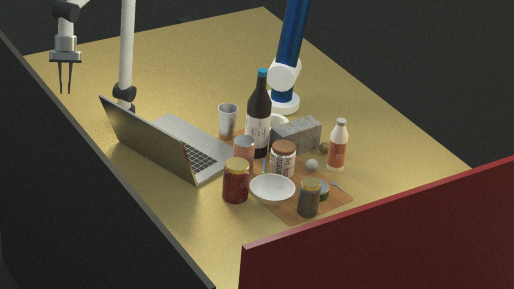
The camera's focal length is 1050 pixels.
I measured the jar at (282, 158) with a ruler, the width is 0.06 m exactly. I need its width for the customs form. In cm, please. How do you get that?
True size ≈ 6.0 cm (as stated)
There's nothing to calculate: the width is 6.0 cm.
